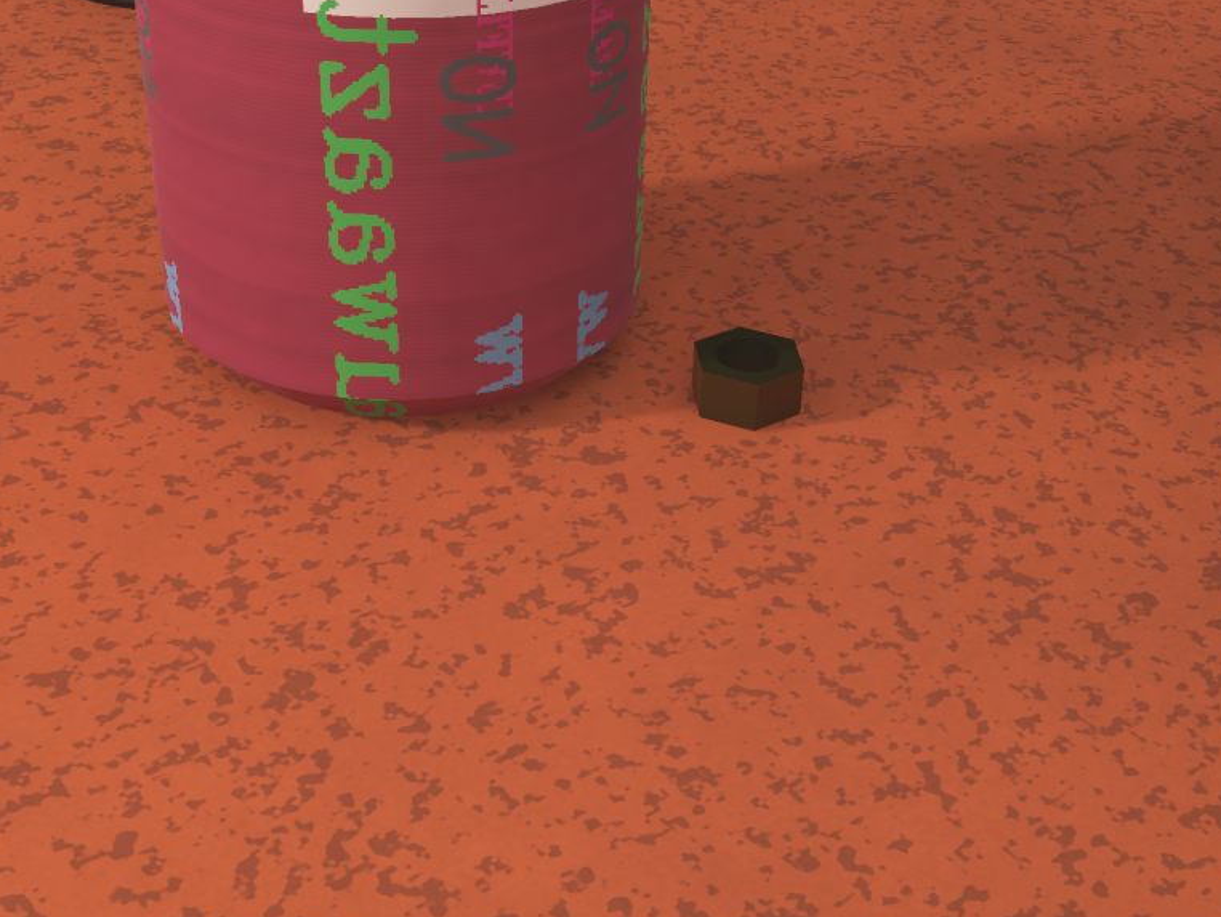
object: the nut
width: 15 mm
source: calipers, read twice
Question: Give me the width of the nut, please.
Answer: 15 mm

